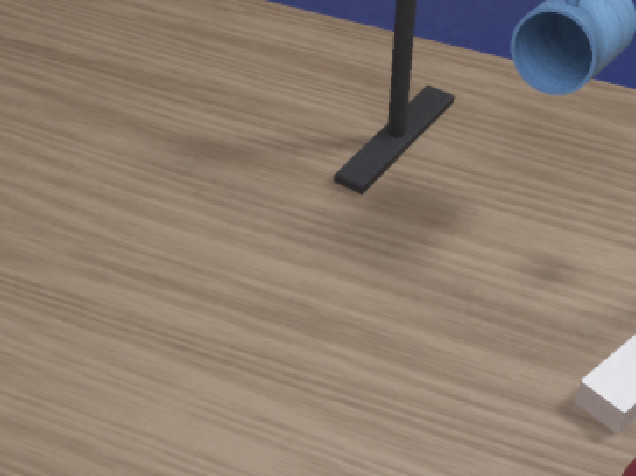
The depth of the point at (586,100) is 1070 millimeters.
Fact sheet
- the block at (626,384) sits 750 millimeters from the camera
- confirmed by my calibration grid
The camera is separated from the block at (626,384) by 750 millimeters.
